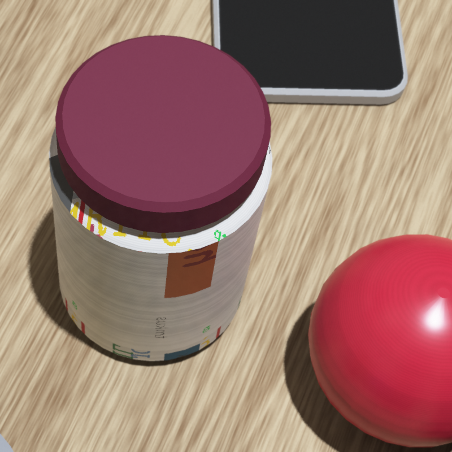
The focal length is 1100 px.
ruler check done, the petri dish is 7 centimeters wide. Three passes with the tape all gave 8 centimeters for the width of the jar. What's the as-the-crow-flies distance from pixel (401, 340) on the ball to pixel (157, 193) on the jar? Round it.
11 centimeters
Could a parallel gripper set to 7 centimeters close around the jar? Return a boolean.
false
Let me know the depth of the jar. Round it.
38 centimeters
